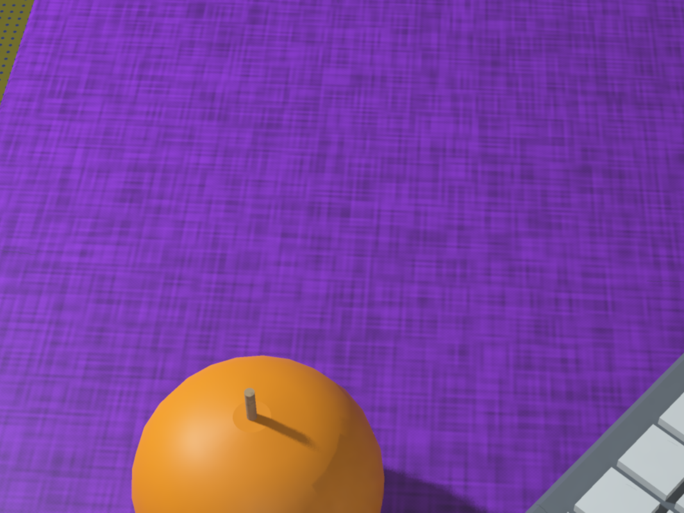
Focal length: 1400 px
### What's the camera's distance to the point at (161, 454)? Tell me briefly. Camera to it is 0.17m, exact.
0.17m.

